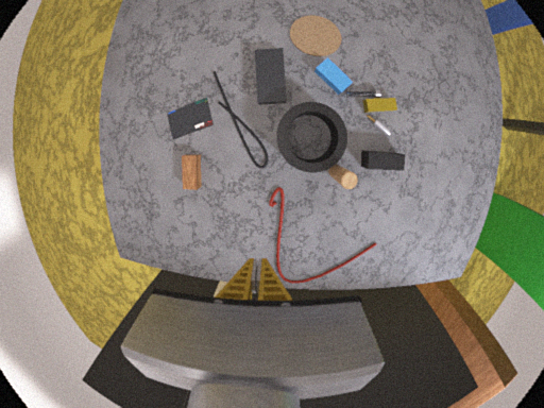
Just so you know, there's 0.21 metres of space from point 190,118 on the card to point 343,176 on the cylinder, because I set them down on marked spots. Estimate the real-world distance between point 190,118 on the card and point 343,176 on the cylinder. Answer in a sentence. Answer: The straight-line distance between point 190,118 on the card and point 343,176 on the cylinder is 0.21 metres.
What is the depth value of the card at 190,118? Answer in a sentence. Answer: The depth of the card at 190,118 is 0.237 metres.
